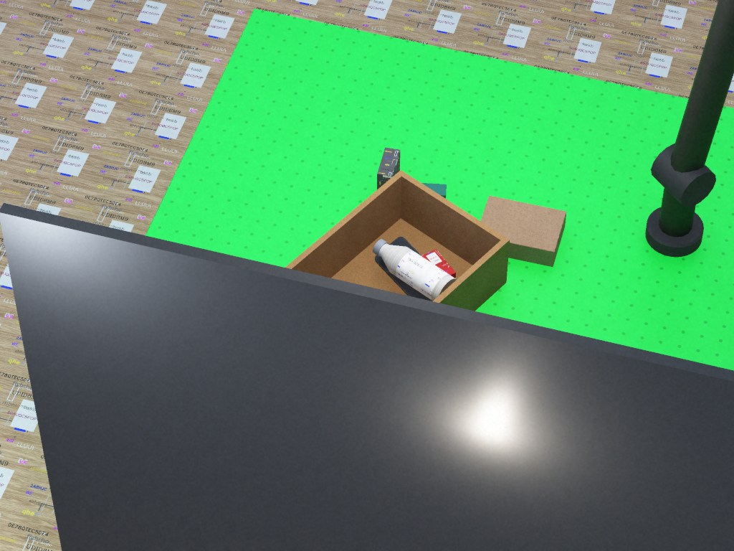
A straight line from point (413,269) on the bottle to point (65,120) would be 155 centimetres long.
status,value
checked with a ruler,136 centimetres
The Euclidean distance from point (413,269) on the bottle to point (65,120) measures 136 centimetres.
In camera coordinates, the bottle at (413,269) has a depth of 352 centimetres.
